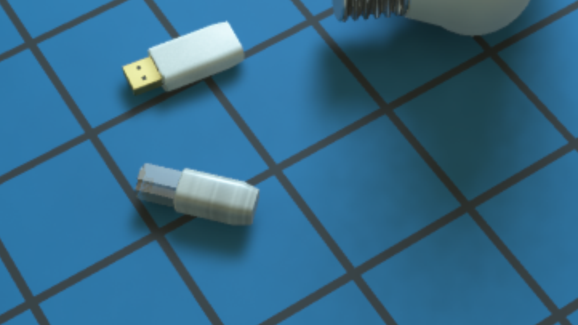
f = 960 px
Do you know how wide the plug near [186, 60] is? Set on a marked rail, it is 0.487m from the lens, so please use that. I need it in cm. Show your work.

Depth ≈ 48.7 cm (as stated)
Edges: (174, 39), (191, 82)
Apparent span = √((191 - 174)² + (82 - 39)²) = 46 px
Real span = depth · apparent span / focal length = 48.7 · 46 / 960 = 2.3 cm
